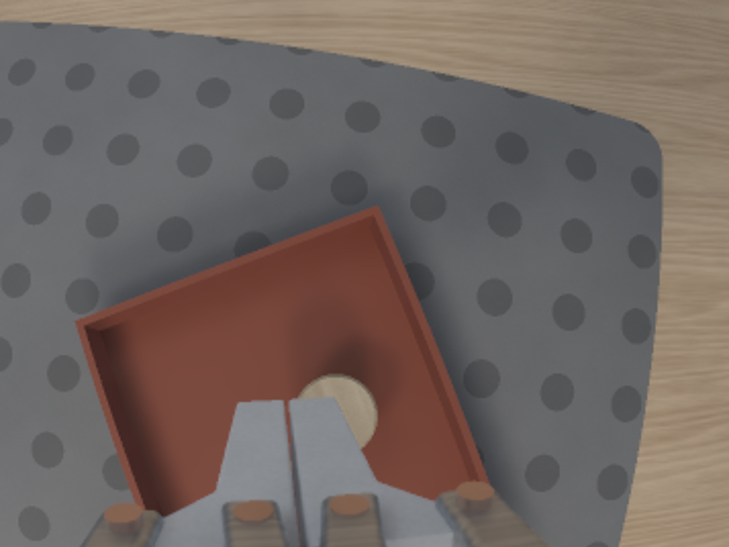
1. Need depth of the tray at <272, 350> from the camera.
0.208m
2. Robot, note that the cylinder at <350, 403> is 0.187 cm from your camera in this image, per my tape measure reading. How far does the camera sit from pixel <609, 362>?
0.22m
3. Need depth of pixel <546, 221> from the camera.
0.229m
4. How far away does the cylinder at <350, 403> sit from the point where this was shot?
It looks closer to 0.187m, so I'd double-check that 0.187 cm.
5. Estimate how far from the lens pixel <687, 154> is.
0.241m
